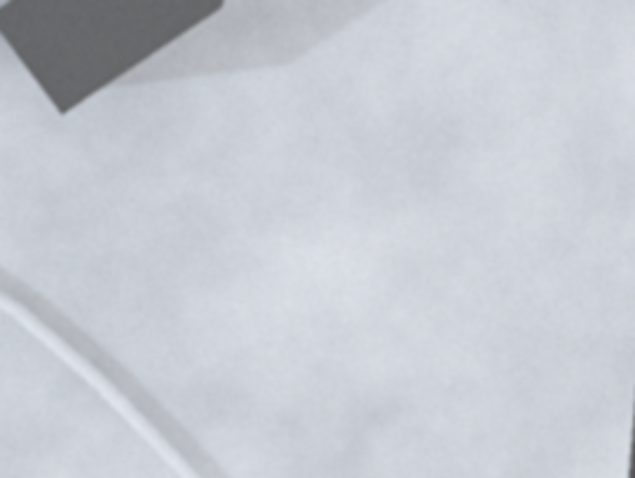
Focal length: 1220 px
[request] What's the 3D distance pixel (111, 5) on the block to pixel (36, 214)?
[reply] about 7.9 cm
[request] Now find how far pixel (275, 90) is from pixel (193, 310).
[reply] about 7.4 cm
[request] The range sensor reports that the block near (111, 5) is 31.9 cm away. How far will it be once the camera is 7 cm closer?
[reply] 24.9 cm
